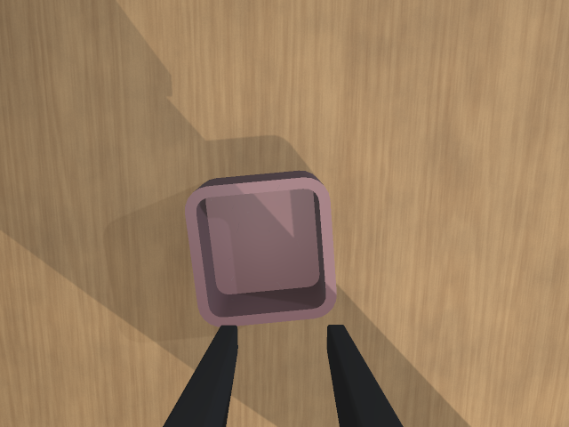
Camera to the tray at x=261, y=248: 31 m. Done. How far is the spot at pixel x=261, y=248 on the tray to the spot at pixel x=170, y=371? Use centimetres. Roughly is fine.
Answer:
12 cm
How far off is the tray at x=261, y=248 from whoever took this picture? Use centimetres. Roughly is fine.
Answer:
I think there's been a mix-up: it looks like 31 cm, not 31 m.
